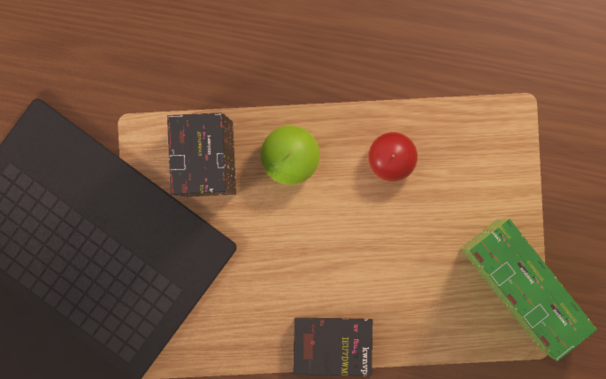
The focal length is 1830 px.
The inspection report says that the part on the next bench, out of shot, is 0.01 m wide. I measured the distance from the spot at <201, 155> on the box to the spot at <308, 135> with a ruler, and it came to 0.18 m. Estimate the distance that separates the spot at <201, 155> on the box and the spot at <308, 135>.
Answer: 0.18 m
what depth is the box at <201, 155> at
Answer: 2.16 m
